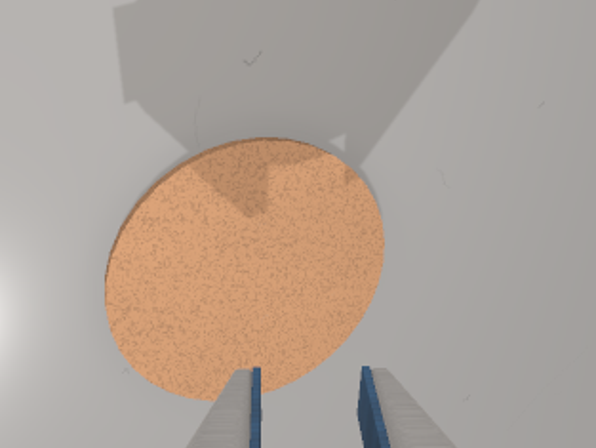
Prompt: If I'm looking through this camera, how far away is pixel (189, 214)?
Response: approximately 15 cm

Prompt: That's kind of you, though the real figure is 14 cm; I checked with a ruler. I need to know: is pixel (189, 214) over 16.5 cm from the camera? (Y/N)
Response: N

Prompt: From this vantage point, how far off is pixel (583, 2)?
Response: approximately 17.2 cm

